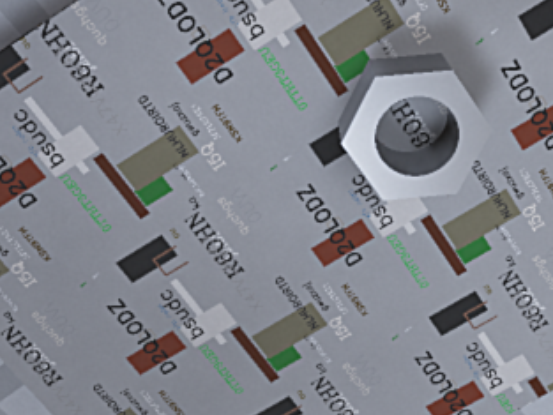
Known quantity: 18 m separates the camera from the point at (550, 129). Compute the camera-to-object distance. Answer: 18 m can't be right. It looks like about 17.9 cm.
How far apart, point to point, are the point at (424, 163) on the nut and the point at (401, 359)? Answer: 5.3 cm or so.
